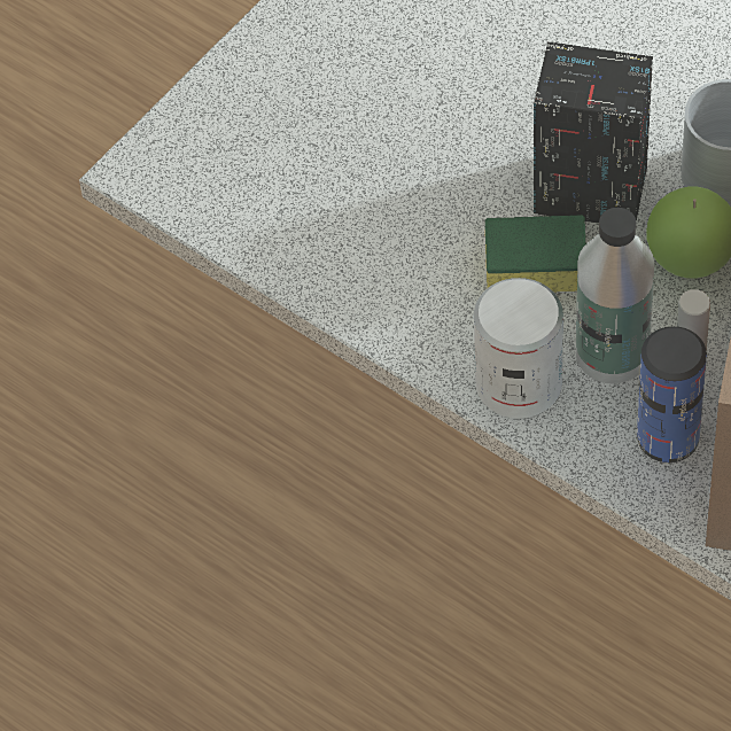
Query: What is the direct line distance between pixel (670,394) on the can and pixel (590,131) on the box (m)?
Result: About 0.26 meters
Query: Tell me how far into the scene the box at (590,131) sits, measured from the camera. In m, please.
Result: About 2.71 meters
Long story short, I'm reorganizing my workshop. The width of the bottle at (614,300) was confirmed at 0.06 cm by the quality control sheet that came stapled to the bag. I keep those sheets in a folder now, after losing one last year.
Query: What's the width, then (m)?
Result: Roughly 0.06 meters. The 0.06 cm figure must have the wrong number or unit.
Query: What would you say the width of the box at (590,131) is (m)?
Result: About 0.1 meters
